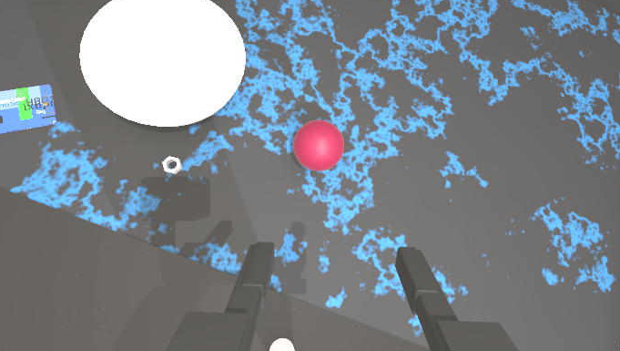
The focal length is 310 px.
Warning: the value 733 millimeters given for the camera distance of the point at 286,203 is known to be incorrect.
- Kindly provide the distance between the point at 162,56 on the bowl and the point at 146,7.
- Estimated: 59 millimeters.
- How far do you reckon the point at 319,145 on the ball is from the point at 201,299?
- They're about 968 millimeters apart.
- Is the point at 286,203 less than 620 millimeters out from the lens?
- Yes
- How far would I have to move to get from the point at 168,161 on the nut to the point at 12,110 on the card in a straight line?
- The distance is about 194 millimeters.
